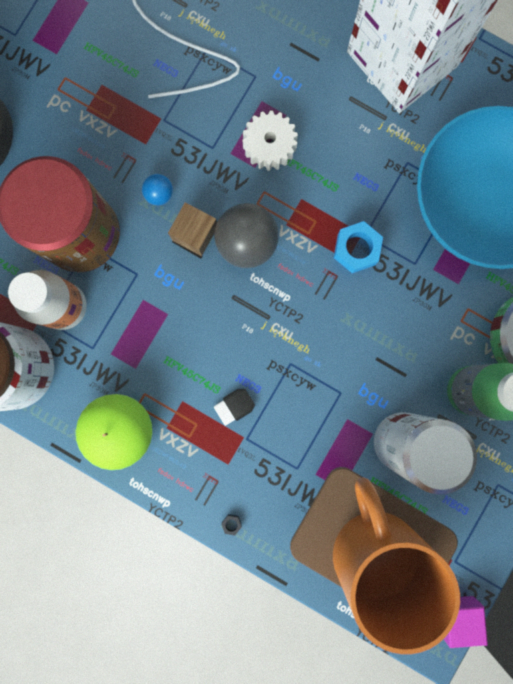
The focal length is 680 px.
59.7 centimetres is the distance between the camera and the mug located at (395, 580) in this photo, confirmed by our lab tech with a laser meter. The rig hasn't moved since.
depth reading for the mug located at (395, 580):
59.7 centimetres
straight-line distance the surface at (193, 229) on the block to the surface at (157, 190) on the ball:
5.4 centimetres
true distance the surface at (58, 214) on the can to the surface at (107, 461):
22.6 centimetres
